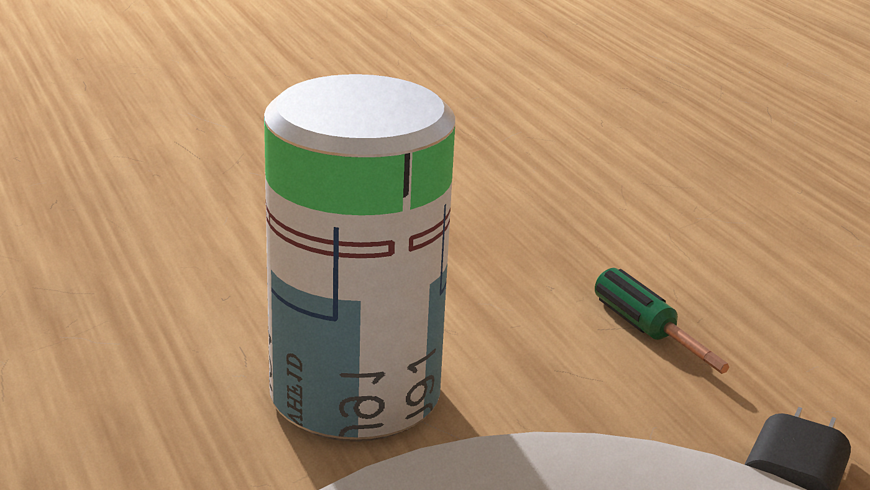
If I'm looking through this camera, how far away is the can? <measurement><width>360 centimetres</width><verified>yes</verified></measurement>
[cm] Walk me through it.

360 centimetres can't be right, so I'll go by the picture.
Real size ≈ 6.4 cm
Opposite edges: (266, 258), (447, 258)
Size in the image = 447 - 266 = 181 px
Focal length ≈ 1290 px
Distance from the camera = focal length · real size / size in the image = 1290 · 6.4 / 181 = 45.6 cm
